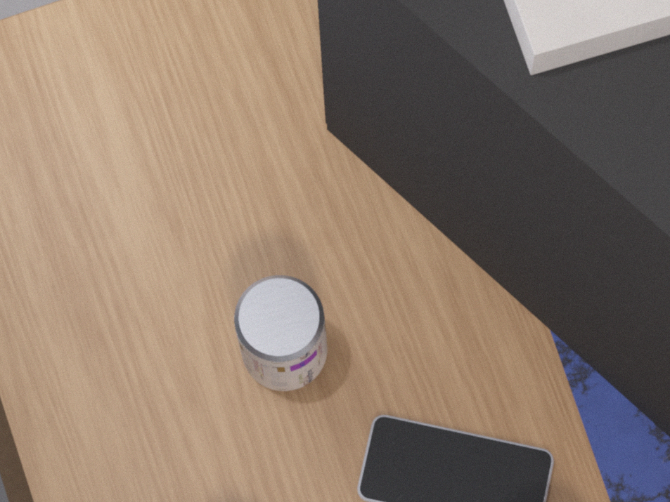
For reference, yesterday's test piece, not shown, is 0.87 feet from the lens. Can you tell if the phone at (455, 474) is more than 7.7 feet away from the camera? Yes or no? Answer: no
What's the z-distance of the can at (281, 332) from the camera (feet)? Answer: approx. 5.7 feet
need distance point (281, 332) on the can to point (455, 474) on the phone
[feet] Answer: approx. 0.7 feet
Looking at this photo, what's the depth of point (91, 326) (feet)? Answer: approx. 6.1 feet
